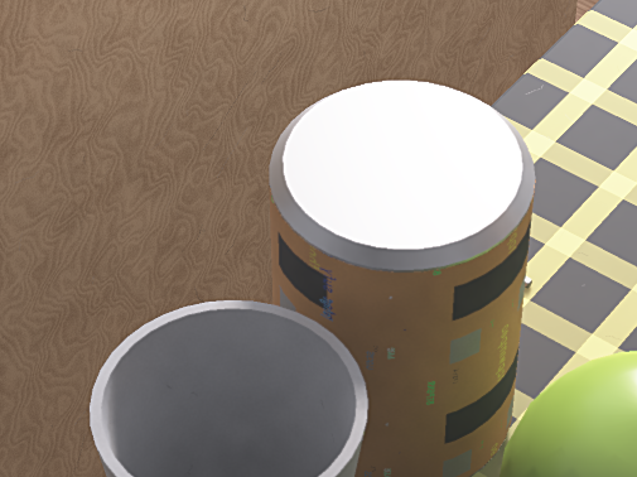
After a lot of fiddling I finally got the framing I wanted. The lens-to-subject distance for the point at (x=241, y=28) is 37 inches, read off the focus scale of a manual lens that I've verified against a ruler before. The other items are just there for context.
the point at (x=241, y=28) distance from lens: 37 inches
